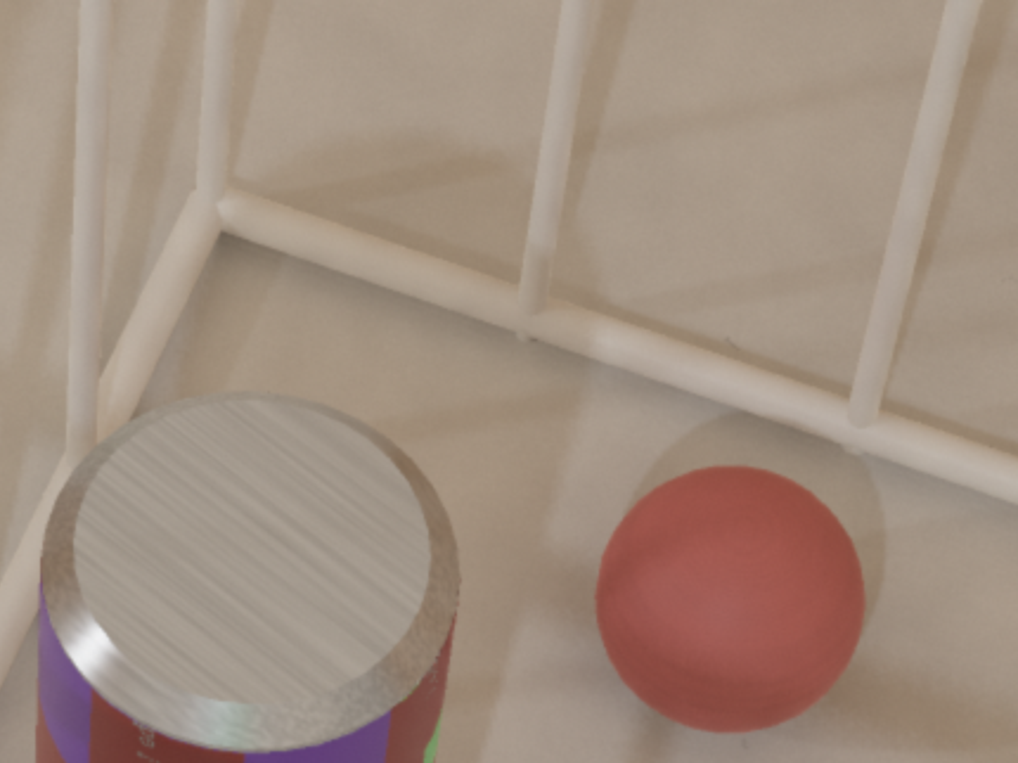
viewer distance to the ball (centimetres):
83.5
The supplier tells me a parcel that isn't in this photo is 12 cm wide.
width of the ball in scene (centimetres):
3.9
